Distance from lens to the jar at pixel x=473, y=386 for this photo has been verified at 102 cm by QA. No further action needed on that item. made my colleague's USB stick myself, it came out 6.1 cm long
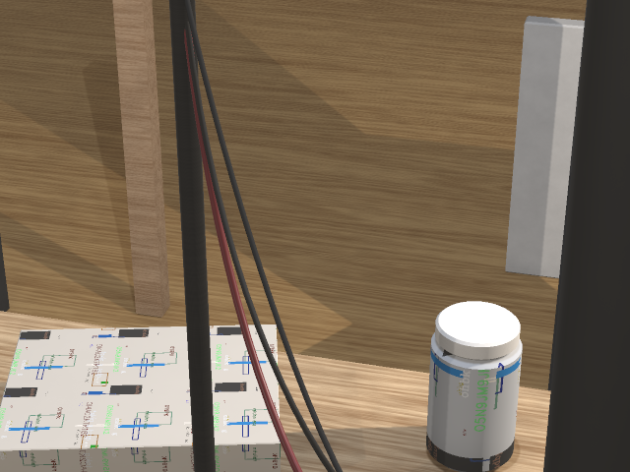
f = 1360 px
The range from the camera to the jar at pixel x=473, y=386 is 102 cm.
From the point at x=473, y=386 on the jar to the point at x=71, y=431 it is 30 cm.
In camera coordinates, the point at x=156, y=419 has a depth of 104 cm.
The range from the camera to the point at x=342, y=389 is 117 cm.
